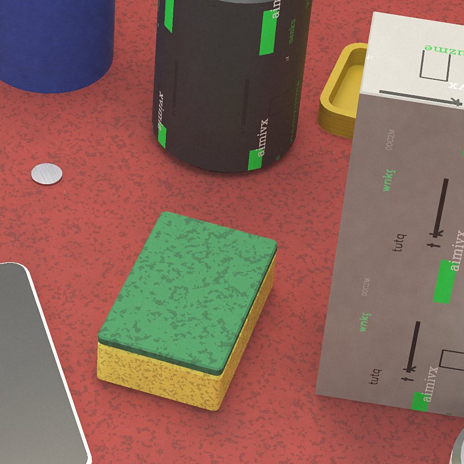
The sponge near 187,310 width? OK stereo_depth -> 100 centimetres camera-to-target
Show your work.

Depth = 100.0 cm (as stated)
Edge pixels: (124, 282), (249, 337)
Size in the image = √((249 - 124)² + (337 - 282)²) = 137 px
Focal length ≈ 1890 px
Actual size = depth × size in the image / focal length = 100.0 × 137 / 1890 = 7.2 cm
